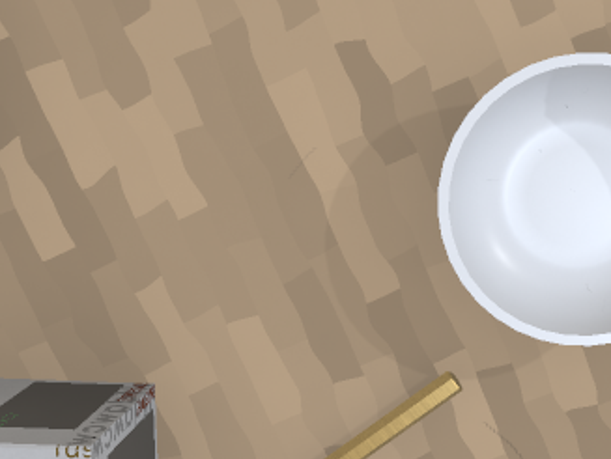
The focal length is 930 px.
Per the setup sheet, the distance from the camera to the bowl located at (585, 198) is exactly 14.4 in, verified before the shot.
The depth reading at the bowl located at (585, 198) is 14.4 in.
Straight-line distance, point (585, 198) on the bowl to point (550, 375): 3.1 in.
